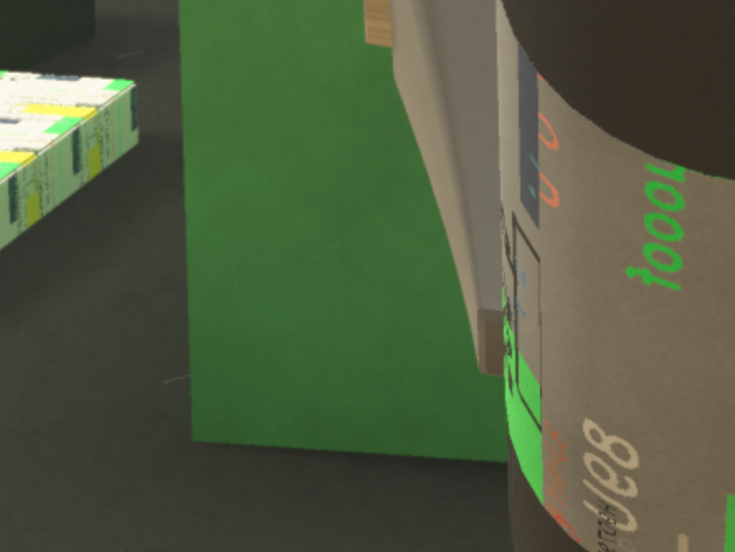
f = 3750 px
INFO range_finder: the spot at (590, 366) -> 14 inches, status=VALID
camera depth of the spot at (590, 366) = 14 inches
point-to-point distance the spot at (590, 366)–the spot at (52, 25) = 36.3 inches
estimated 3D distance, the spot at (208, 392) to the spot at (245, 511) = 1.9 inches
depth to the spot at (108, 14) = 52.1 inches
